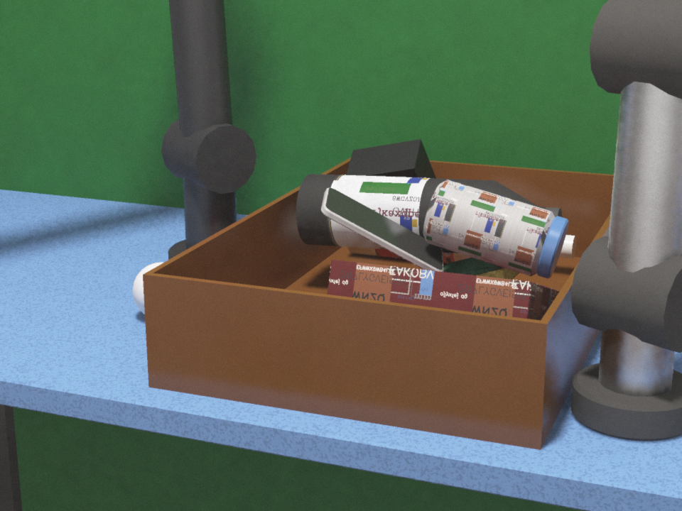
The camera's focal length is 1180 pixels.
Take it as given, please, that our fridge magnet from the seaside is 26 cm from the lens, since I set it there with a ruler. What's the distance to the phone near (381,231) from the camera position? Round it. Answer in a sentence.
The z-distance from the camera to the phone near (381,231) is 130 cm.
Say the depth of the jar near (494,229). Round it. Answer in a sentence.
The camera sees the jar near (494,229) at a depth of 126 cm.
